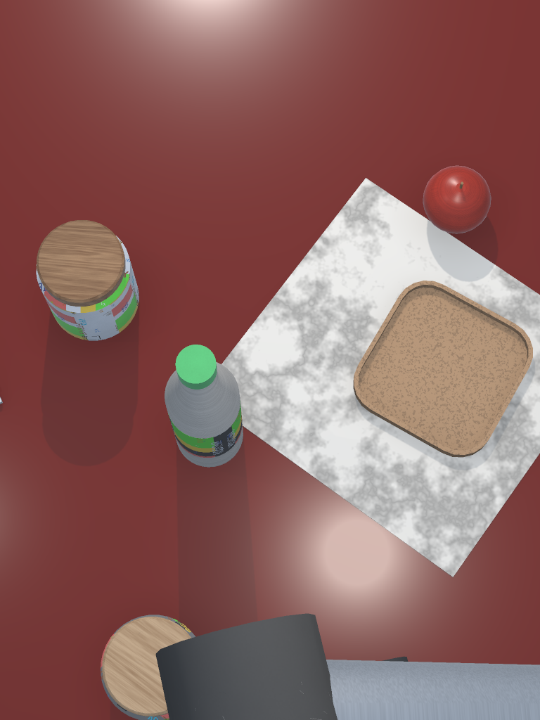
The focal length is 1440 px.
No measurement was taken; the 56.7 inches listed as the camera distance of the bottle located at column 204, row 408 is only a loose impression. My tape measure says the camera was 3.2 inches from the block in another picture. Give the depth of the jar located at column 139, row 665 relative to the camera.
44.5 inches

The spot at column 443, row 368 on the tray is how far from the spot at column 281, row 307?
6.2 inches

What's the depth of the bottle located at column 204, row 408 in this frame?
43.8 inches

